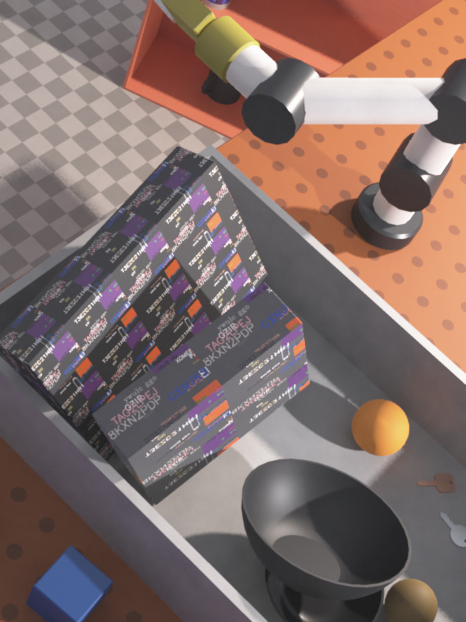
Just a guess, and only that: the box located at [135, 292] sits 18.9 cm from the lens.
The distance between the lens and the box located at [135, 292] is 116.8 cm.
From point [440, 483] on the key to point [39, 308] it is 53.5 cm.
